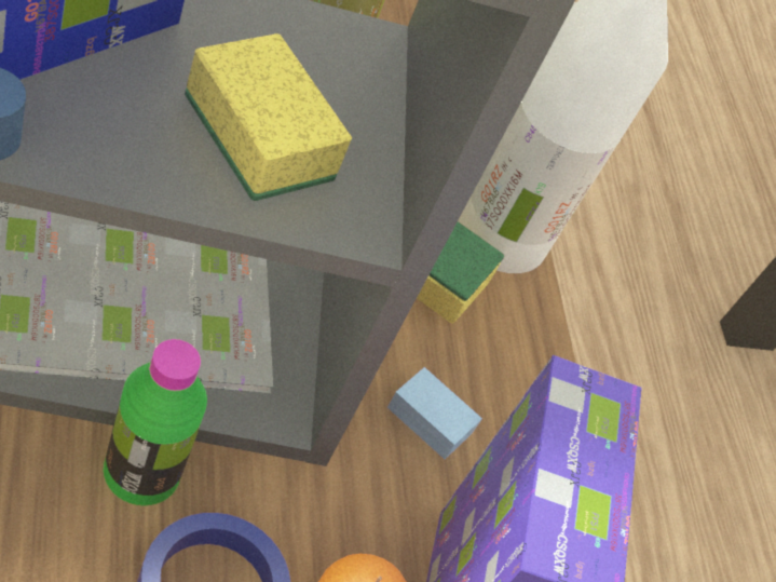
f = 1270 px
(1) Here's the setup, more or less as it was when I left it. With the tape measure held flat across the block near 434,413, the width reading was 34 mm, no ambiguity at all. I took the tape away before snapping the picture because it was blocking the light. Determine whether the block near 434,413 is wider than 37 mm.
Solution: no
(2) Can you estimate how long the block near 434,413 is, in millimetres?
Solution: 50 mm
